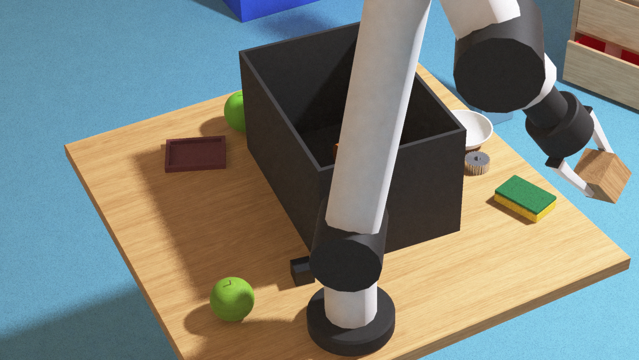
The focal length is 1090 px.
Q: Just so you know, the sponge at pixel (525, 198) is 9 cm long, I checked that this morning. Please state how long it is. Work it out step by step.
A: True size = 9.0 cm, as given
There's nothing to calculate: the length is 9.0 cm.
